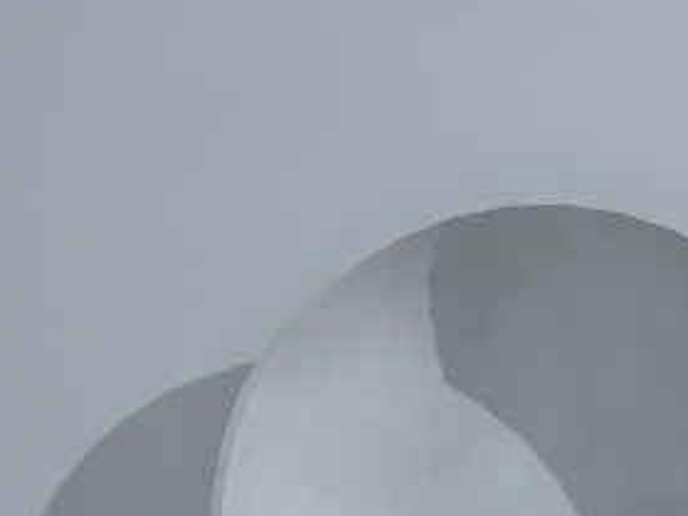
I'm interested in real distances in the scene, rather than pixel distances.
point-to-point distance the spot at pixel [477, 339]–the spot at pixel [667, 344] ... 0.055 m
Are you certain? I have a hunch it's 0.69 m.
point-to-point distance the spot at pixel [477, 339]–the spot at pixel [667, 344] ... 0.055 m
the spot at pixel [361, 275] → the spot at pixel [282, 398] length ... 0.041 m
